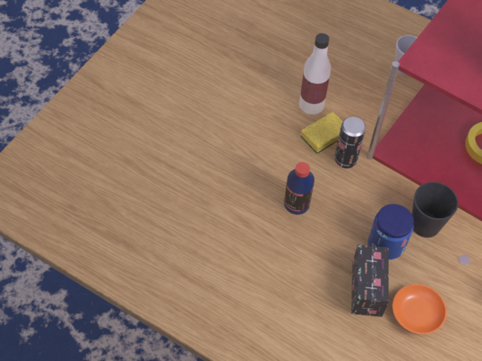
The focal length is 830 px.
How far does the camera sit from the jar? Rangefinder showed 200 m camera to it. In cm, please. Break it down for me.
200 m can't be right, so I'll go by the picture.
True size ≈ 7.8 cm
Opposite edges: (373, 223), (409, 238)
Size in the image = √((409 - 373)² + (238 - 223)²) = 39 px
Distance = focal length · true size / size in the image = 830 · 7.8 / 39 = 166.0 cm
